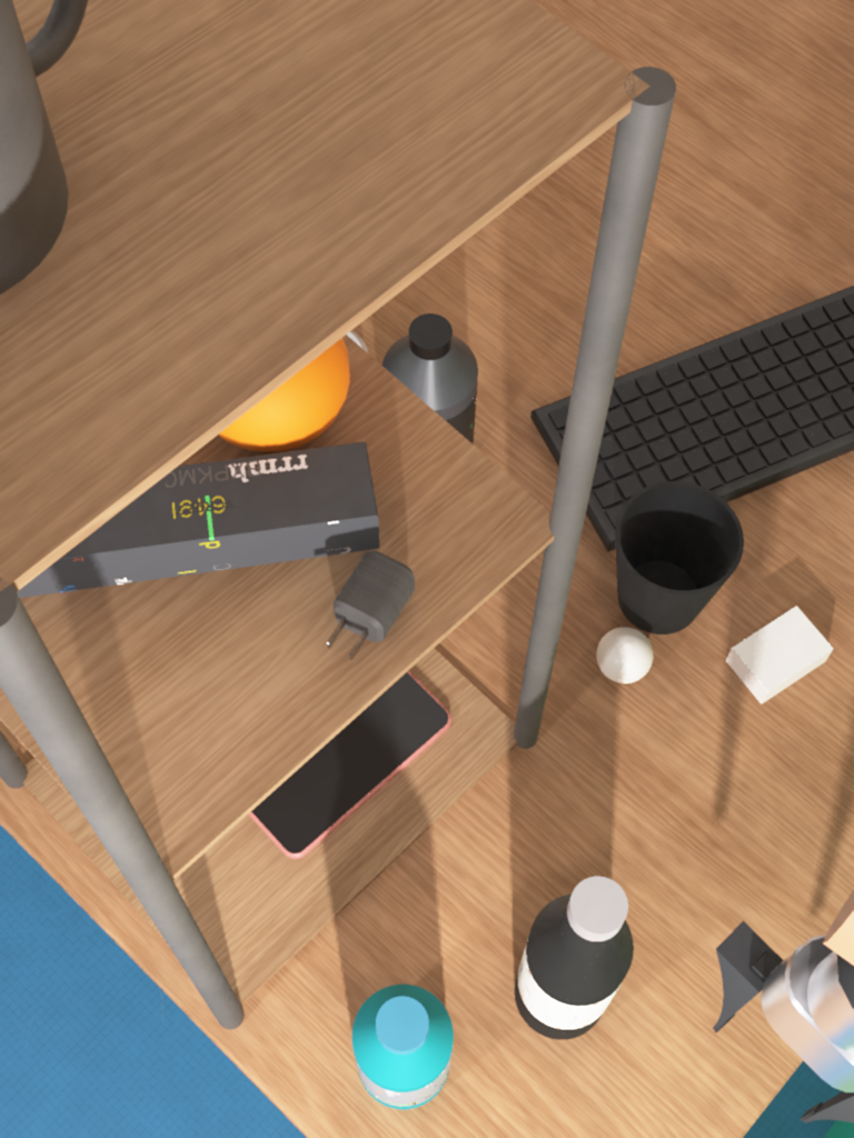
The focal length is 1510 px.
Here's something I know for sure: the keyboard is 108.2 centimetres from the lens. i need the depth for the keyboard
Based on your figure, 108.2 centimetres.
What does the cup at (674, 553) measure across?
7.9 centimetres
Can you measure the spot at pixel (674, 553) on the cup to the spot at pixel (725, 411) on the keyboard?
12.5 centimetres
